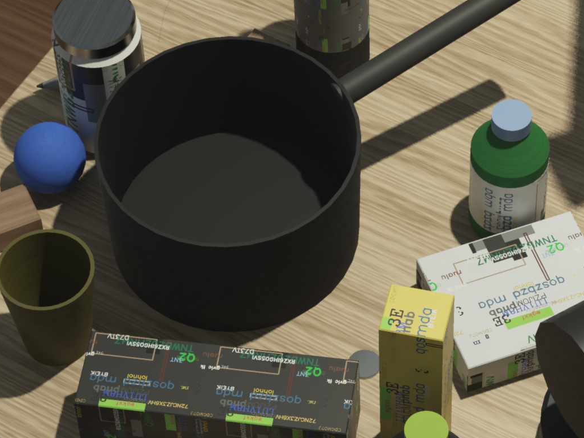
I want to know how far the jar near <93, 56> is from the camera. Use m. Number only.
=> 2.01
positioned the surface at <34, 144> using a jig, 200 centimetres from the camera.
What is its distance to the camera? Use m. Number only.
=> 2
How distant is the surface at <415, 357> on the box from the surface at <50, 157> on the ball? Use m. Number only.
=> 0.38
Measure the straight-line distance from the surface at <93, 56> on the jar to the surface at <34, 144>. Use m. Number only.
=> 0.09
